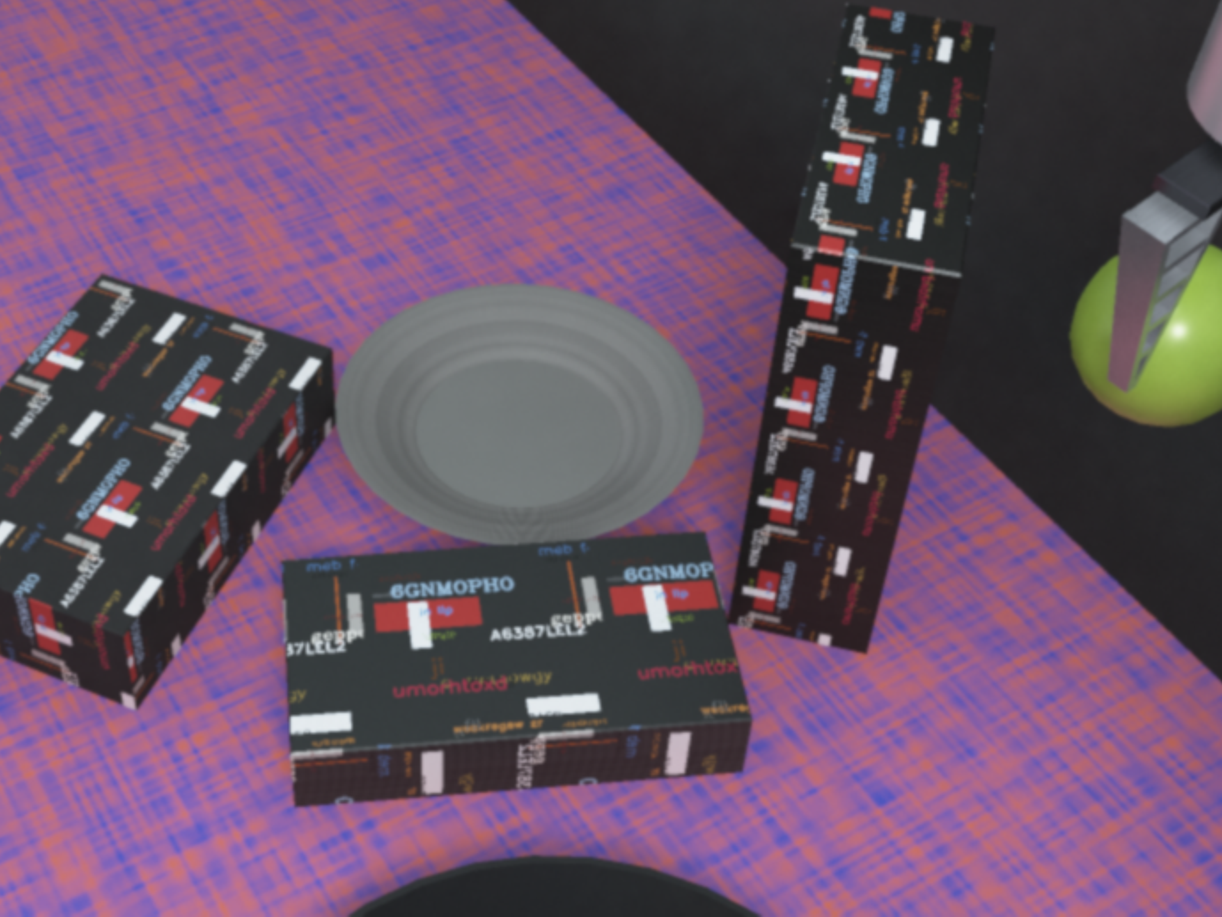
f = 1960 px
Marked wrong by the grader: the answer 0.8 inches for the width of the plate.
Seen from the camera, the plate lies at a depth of 35.9 inches.
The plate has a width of 6.5 inches.
